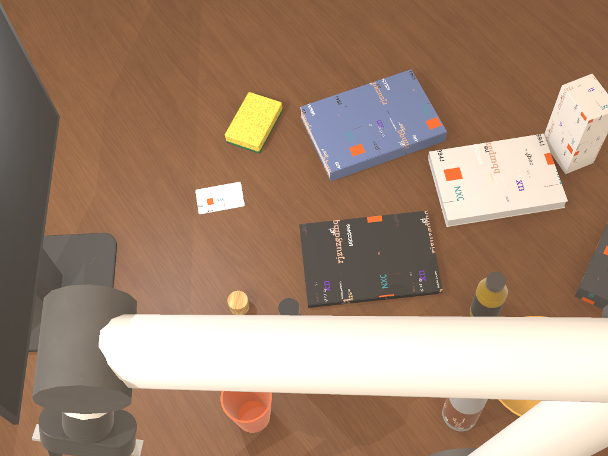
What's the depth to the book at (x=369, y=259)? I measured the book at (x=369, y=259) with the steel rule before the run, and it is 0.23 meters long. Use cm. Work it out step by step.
True span ≈ 23.0 cm, as given
Edge pixels: (303, 266), (434, 252)
Span in pixels = √((434 - 303)² + (266 - 252)²) = 132 px
Focal length ≈ 820 px
Distance from the camera = focal length · true span / span in pixels = 820 · 23.0 / 132 = 142.9 cm
